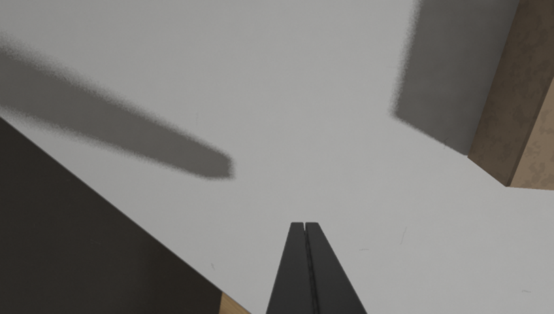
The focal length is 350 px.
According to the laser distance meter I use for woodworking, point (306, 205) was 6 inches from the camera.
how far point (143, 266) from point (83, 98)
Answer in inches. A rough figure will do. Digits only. 18
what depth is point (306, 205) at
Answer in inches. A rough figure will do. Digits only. 6
